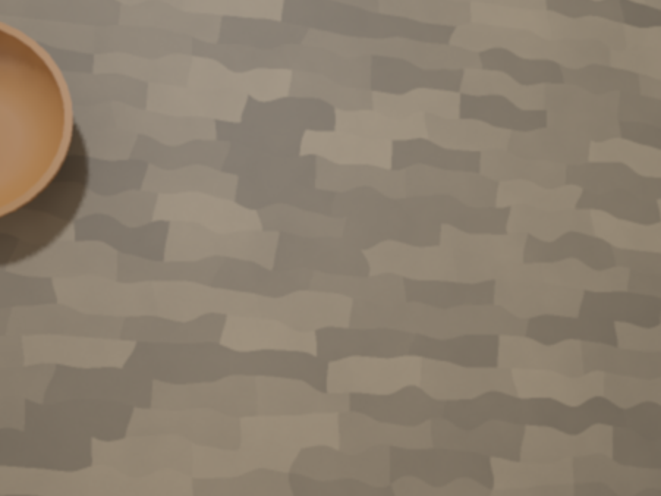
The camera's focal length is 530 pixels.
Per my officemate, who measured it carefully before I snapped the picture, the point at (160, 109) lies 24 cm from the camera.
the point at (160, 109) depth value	24 cm
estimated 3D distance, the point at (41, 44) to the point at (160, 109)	6 cm
